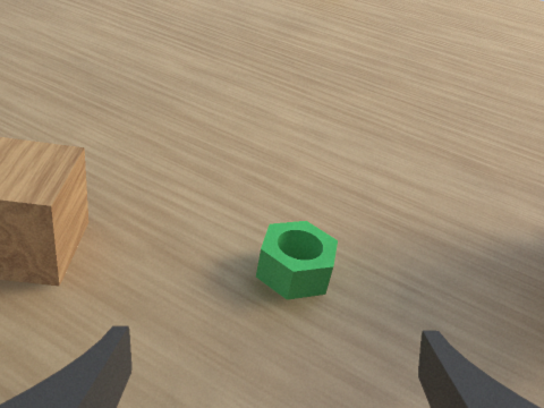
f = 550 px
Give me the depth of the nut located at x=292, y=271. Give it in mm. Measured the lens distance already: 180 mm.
180 mm
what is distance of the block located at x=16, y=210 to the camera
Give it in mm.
160 mm
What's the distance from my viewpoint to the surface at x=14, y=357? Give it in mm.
154 mm
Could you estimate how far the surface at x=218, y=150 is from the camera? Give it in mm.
262 mm
